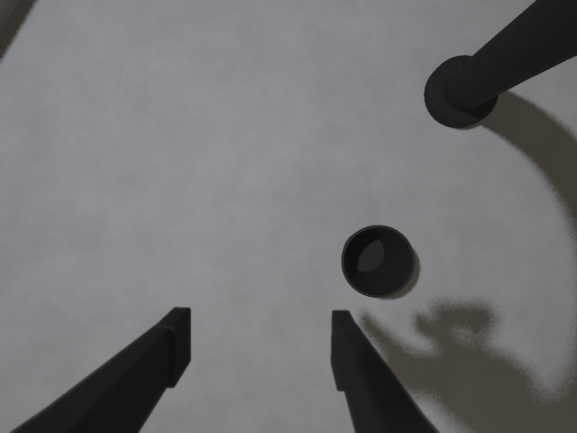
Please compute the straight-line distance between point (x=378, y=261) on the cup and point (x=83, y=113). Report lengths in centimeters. 45.6 cm
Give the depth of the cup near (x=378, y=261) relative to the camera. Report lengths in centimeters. 46.9 cm
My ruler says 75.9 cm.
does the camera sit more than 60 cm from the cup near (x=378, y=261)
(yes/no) Yes
